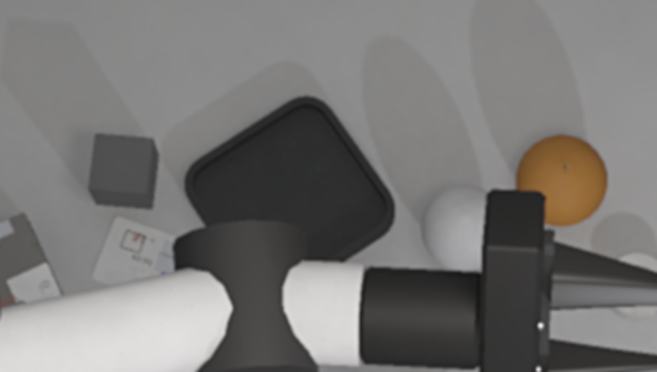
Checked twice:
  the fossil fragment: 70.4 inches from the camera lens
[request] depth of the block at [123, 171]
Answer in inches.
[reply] Approx. 60.3 inches.
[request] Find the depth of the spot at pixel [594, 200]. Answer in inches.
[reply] Approx. 59.5 inches.
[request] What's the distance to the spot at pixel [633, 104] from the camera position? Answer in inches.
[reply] Approx. 62.3 inches.
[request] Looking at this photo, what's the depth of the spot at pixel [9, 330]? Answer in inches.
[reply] Approx. 42.2 inches.
